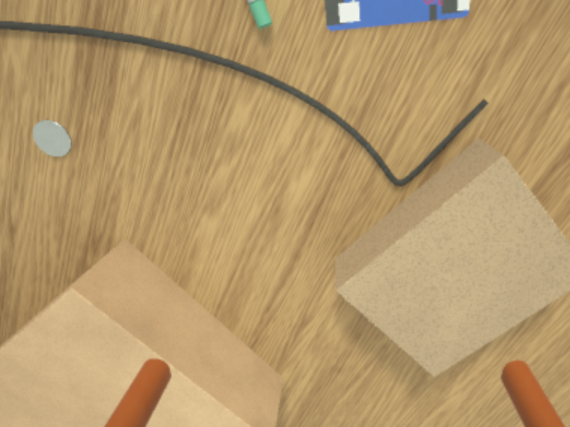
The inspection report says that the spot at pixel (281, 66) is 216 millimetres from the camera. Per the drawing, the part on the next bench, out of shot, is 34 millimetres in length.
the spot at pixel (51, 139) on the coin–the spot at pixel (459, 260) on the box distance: 230 millimetres
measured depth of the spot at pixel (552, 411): 72 millimetres
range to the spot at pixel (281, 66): 216 millimetres
